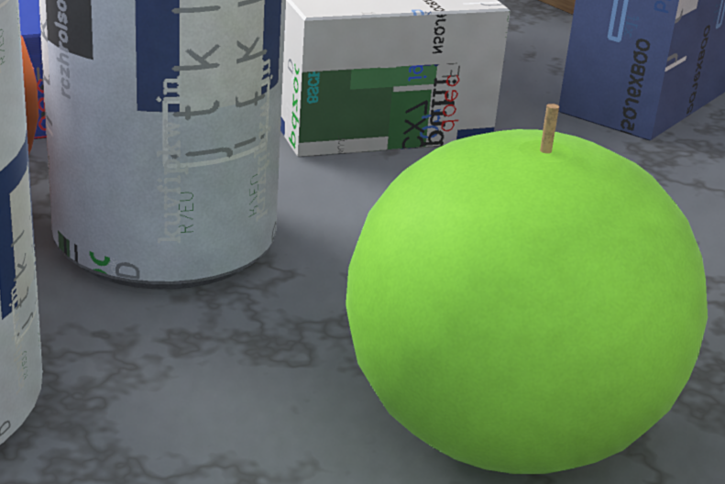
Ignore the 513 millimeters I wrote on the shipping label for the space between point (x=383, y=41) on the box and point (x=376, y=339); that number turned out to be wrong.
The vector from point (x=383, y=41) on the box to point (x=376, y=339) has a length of 178 millimeters.
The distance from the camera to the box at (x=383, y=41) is 423 millimeters.
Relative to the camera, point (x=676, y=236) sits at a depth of 264 millimeters.
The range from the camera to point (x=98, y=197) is 335 millimeters.
